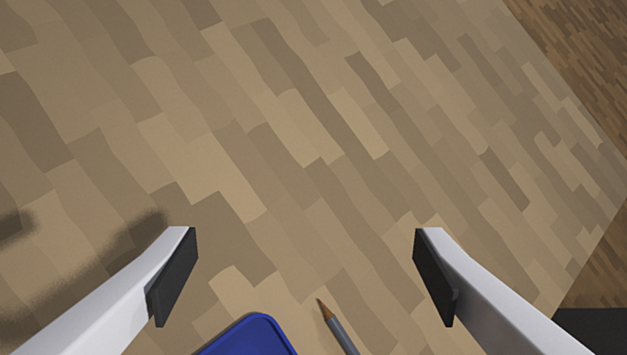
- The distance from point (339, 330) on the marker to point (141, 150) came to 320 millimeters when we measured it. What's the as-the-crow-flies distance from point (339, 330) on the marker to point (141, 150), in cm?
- 32 centimeters.
